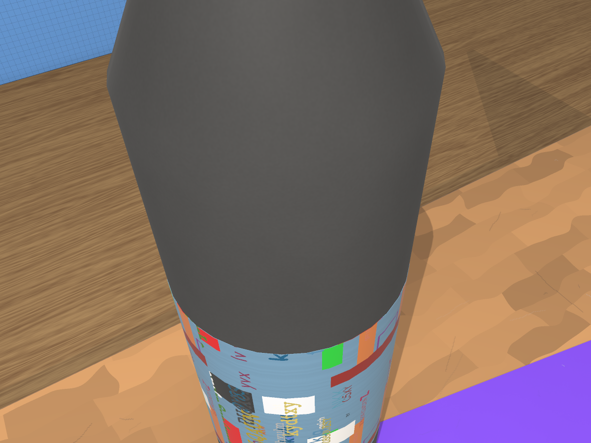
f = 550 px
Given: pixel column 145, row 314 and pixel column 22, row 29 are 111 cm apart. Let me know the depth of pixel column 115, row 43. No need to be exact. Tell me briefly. 12 cm from the camera.
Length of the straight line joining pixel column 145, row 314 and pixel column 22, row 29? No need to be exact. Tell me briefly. Using the given value, 111 cm.
